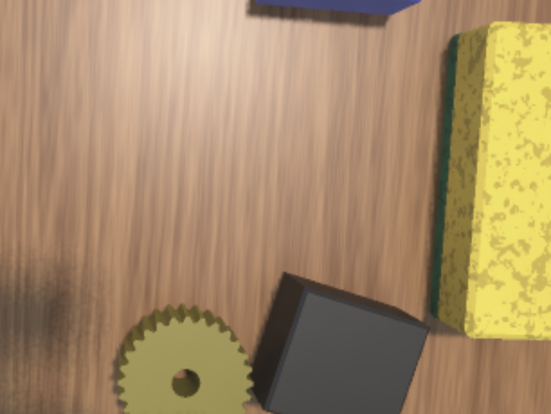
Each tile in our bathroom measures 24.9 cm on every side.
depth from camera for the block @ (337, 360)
24 cm
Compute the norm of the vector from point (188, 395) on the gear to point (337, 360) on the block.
5 cm
